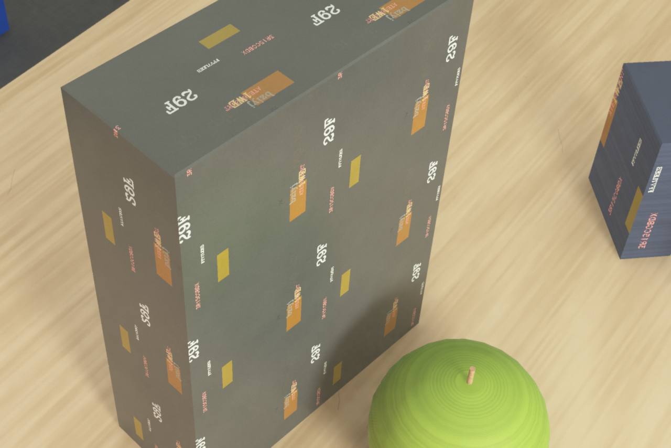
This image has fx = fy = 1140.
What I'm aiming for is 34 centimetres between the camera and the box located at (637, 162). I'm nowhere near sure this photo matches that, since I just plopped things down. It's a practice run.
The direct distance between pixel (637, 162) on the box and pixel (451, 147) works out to 12.8 centimetres.
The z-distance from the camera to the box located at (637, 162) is 60.9 centimetres.
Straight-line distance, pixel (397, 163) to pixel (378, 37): 7.6 centimetres.
